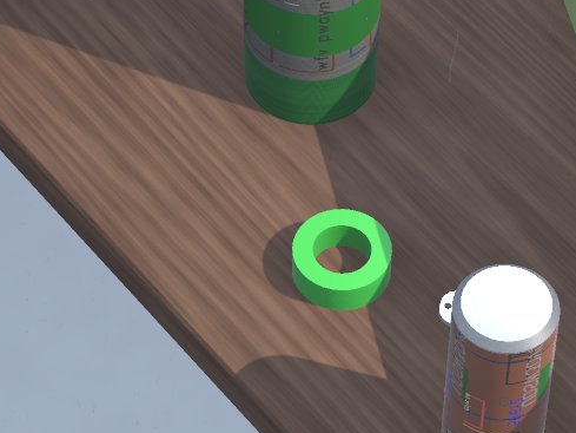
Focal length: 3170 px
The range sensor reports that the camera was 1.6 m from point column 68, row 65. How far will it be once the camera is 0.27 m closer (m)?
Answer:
That comes to 1.33 m.
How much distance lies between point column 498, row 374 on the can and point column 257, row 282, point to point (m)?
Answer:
The direct distance between point column 498, row 374 on the can and point column 257, row 282 works out to 0.18 m.
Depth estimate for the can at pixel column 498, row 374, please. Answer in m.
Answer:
The can at pixel column 498, row 374 sits 1.38 m from the camera.
